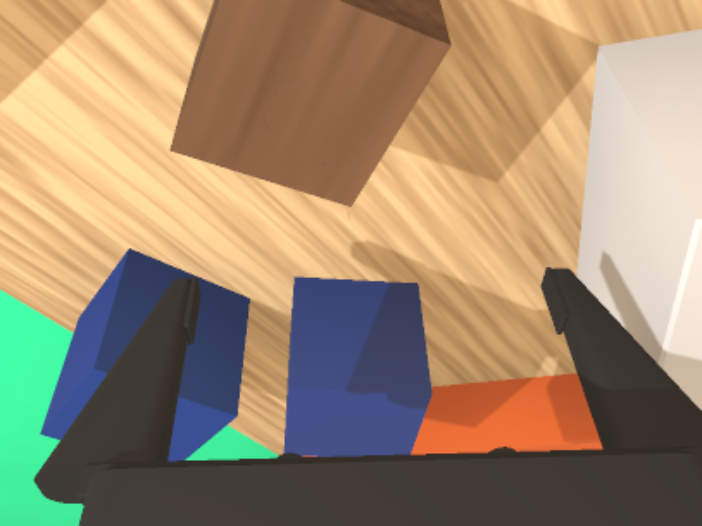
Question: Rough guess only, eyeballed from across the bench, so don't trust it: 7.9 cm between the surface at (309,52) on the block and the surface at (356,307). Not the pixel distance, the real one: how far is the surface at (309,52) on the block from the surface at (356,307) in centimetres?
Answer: 10.6

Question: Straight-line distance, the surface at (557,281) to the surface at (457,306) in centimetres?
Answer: 7.3

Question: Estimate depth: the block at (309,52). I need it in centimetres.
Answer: 11.4

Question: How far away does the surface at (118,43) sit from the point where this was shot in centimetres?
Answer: 14.9

